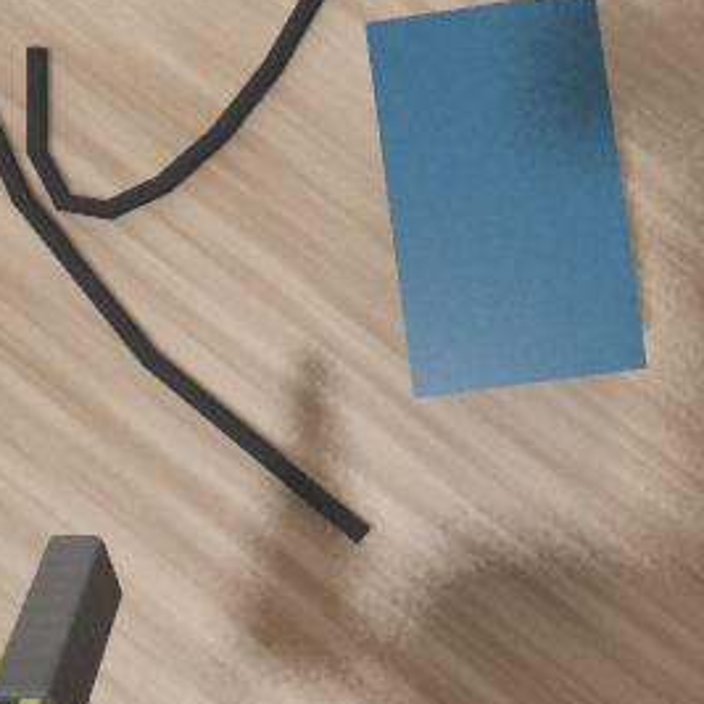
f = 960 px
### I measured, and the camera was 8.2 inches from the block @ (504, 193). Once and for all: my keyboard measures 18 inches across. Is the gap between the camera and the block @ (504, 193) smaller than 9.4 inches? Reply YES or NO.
YES

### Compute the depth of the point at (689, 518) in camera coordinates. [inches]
approx. 9.8 inches

